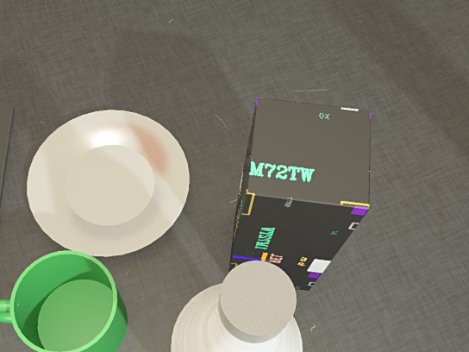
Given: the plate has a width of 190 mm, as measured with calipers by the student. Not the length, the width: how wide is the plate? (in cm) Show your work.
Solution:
Actual size ≈ 19.0 cm, as given
No estimate is needed, so the answer is 19.0 cm.
